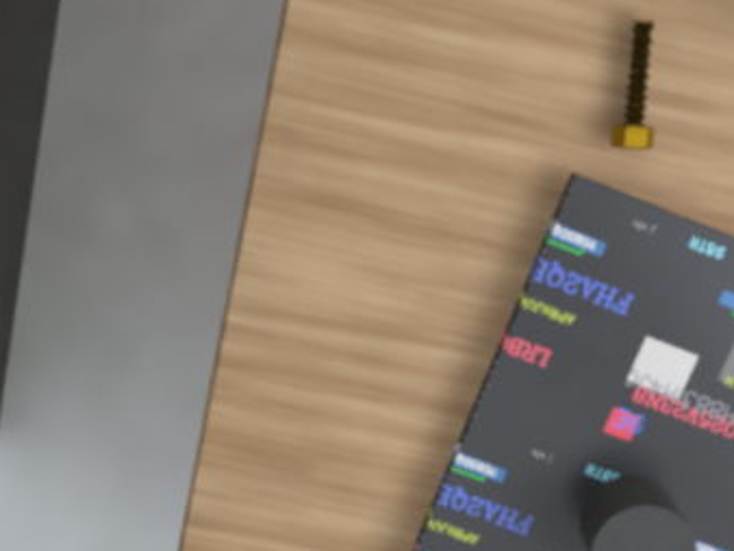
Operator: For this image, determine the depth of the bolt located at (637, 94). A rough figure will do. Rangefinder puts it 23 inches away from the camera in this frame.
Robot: 23 inches
